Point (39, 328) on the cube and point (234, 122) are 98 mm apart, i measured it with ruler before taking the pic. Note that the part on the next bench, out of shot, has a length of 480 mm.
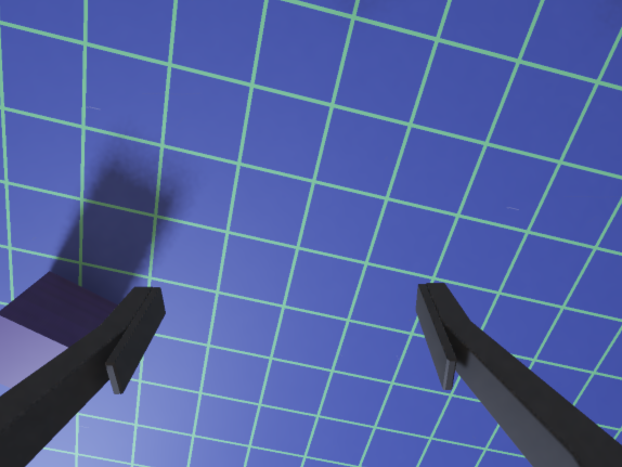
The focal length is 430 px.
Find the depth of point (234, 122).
146 mm.
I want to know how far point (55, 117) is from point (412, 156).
124 mm.
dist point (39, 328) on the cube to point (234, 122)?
98 mm.
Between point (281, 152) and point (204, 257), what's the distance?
52 mm.
